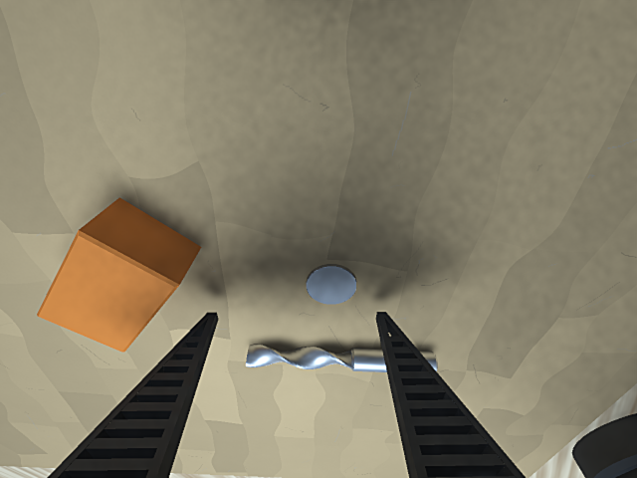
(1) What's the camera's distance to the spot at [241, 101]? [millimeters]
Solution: 87
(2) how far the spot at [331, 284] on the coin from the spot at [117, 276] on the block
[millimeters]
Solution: 74
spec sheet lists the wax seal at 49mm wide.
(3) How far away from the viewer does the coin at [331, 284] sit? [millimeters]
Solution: 122
